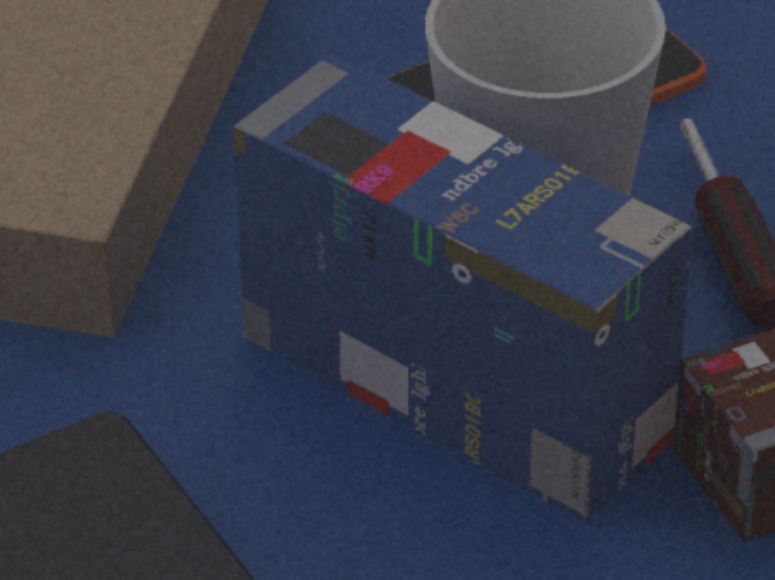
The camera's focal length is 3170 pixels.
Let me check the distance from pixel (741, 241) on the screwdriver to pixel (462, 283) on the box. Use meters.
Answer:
0.161 metres
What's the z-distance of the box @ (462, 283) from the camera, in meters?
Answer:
1.126 metres
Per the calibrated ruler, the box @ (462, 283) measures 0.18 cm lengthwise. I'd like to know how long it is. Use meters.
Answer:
0.18 cm can't be right. It looks like about 0.181 metres.
